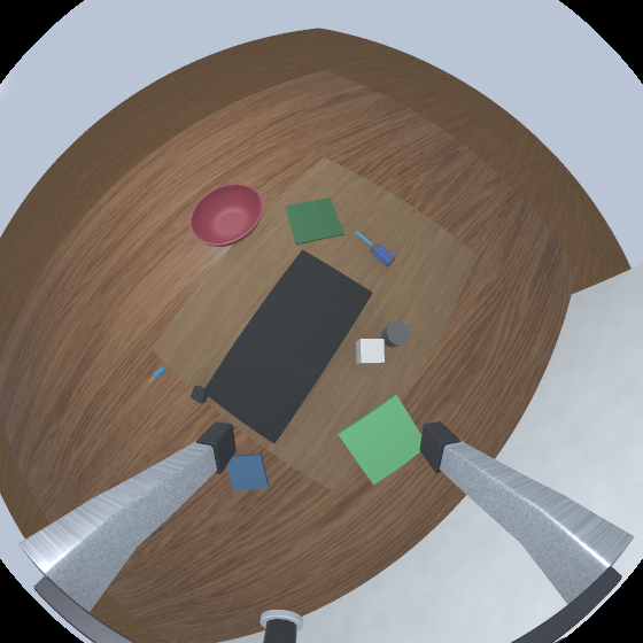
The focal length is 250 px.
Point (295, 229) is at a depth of 41 centimeters.
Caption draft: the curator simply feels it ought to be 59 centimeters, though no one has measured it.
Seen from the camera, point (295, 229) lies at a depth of 41 centimeters.
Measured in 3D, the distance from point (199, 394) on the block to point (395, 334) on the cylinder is 30 centimeters.
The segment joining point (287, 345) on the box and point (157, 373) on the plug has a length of 23 centimeters.
